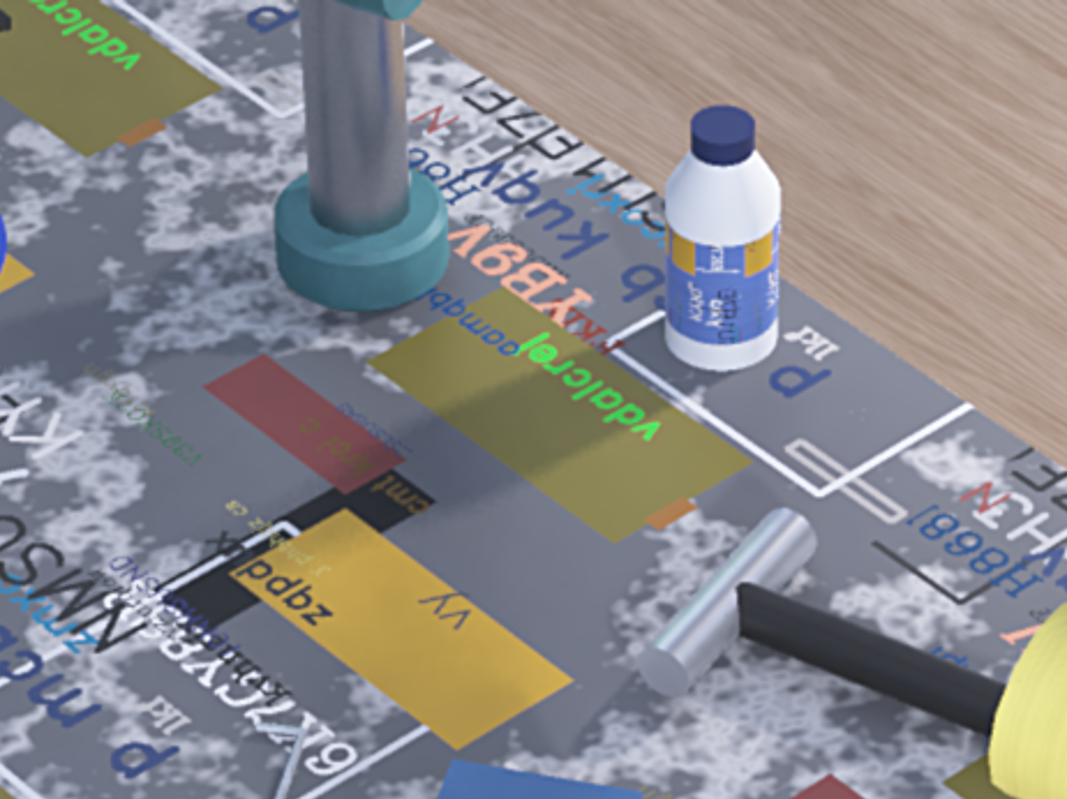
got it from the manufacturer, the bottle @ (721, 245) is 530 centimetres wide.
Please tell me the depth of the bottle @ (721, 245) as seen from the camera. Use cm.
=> approximately 257 centimetres
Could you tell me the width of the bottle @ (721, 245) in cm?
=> I think there's been a mix-up: it looks like 5 centimetres, not 530 centimetres.
